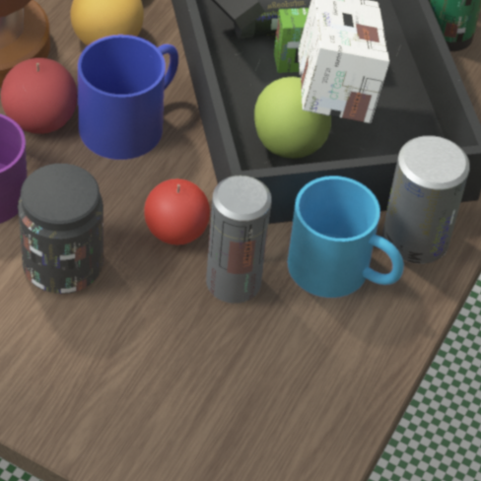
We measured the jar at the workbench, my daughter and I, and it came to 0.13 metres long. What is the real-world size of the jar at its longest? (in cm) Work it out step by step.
Real size = 13.0 cm (given)
So the length is 13.0 cm.
